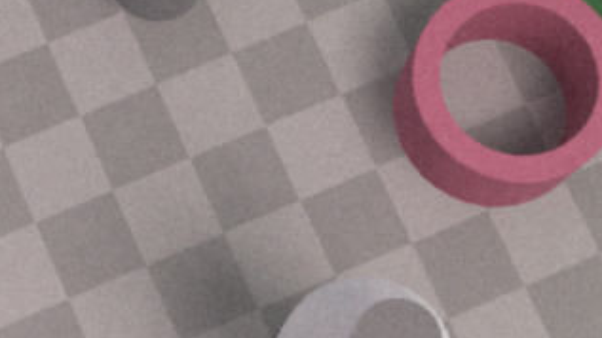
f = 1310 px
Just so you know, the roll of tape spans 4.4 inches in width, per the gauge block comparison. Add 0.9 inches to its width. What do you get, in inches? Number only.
5.3

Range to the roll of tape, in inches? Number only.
25.7

